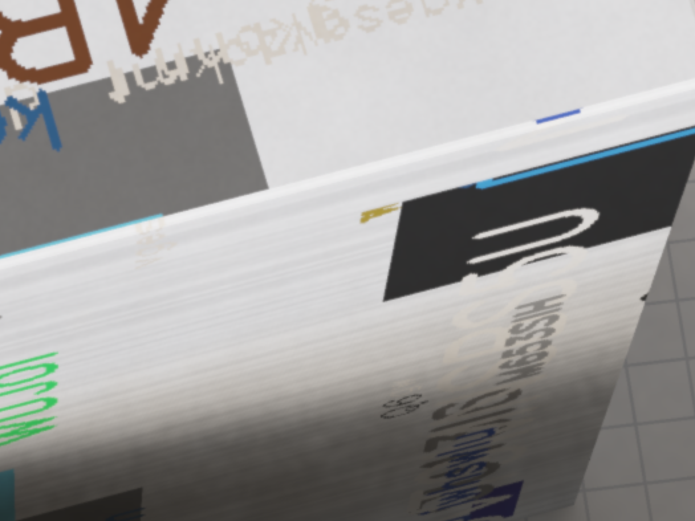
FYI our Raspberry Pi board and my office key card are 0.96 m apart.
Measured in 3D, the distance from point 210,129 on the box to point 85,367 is 0.05 m.
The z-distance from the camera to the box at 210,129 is 0.54 m.
